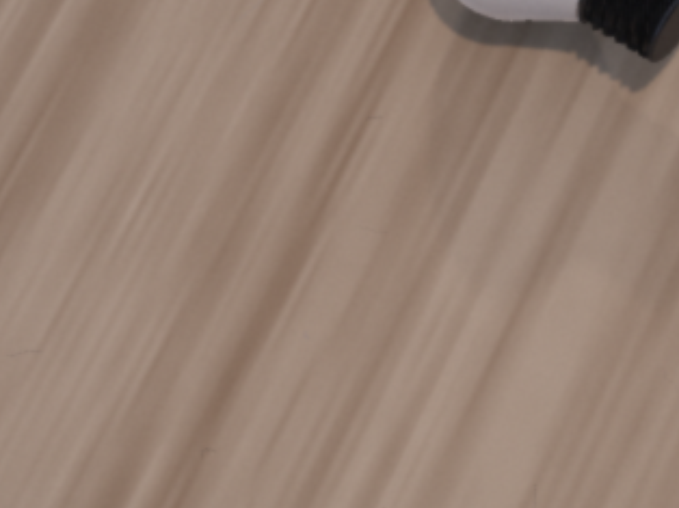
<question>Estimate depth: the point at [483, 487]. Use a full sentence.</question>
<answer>Relative to the camera, the point at [483, 487] sits at a depth of 22.4 centimetres.</answer>
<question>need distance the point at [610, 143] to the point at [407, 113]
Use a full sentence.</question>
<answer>The point at [610, 143] and the point at [407, 113] are 4.2 centimetres apart.</answer>
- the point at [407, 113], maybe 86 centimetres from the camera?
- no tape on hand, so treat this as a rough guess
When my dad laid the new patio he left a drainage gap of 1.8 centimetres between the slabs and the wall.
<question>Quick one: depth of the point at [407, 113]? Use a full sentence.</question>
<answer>The z-distance from the camera to the point at [407, 113] is 25.3 centimetres.</answer>
